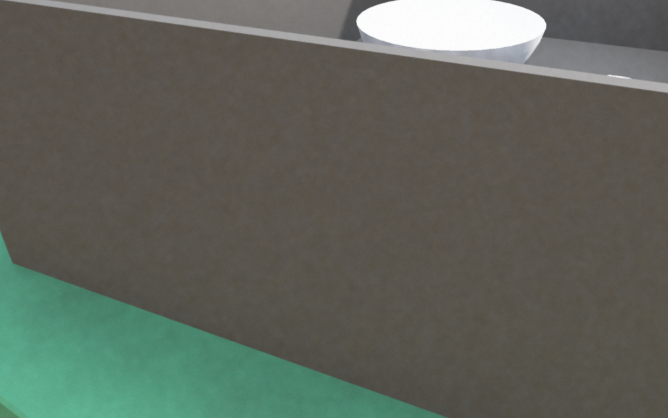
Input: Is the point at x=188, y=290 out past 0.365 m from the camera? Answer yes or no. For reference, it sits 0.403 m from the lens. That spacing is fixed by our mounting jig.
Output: yes
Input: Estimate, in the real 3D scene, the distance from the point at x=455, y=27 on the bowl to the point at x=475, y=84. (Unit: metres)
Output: I get 0.628 m.
